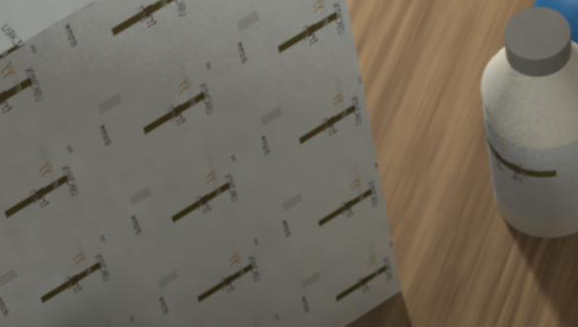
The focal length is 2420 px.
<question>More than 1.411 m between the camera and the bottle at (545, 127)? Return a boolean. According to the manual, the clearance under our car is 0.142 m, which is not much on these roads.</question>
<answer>false</answer>
